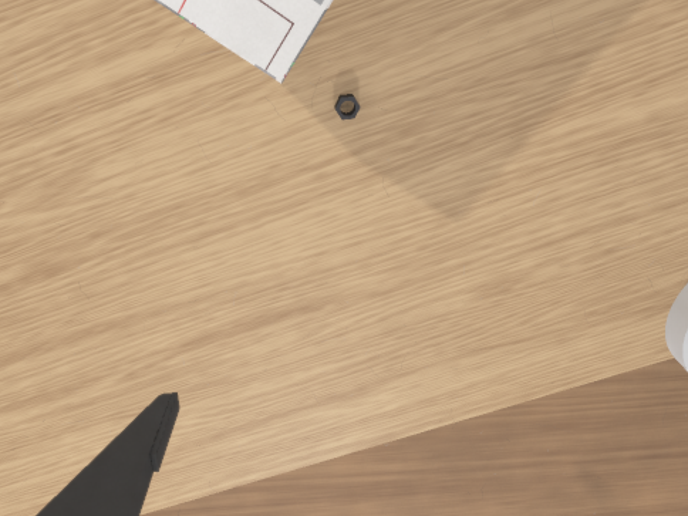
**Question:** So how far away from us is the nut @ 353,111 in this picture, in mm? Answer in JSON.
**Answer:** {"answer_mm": 268}

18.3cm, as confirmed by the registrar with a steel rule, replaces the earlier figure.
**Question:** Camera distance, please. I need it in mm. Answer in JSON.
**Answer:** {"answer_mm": 183}

